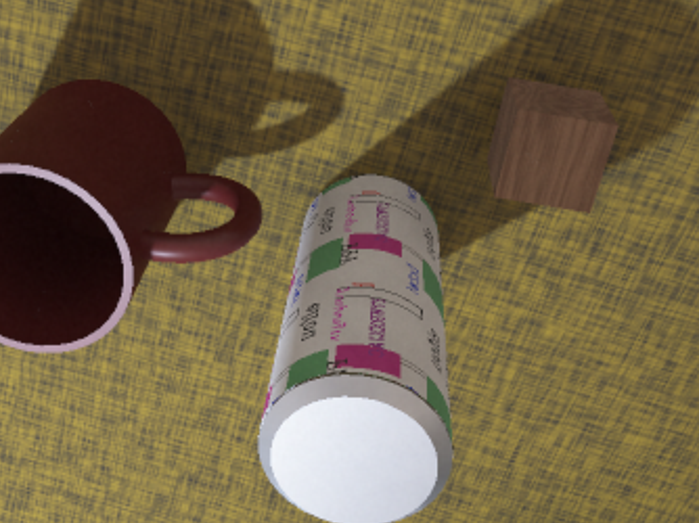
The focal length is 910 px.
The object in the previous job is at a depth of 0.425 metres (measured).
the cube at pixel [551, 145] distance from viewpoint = 0.311 metres
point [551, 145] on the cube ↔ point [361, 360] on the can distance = 0.111 metres
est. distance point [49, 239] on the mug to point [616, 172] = 0.221 metres
